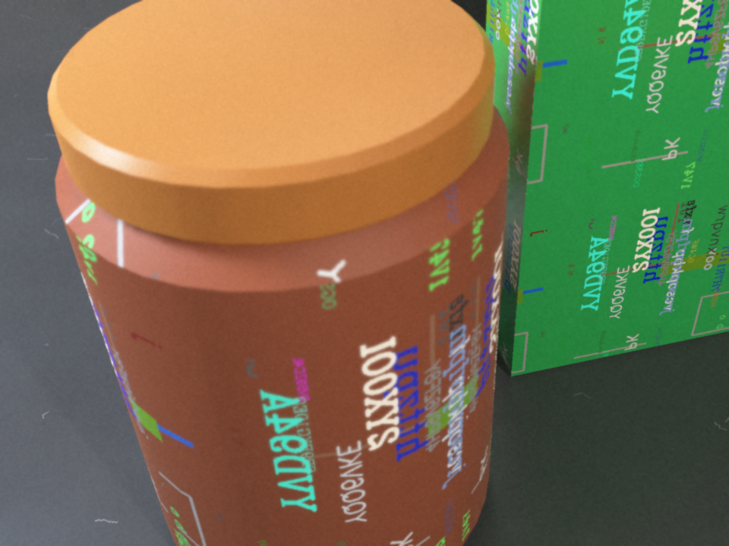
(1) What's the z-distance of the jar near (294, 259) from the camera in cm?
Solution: 14.4 centimetres
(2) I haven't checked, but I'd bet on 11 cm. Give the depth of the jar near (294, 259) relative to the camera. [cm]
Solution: 14.4 centimetres
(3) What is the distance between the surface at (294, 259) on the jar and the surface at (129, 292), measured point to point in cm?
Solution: 3.1 centimetres
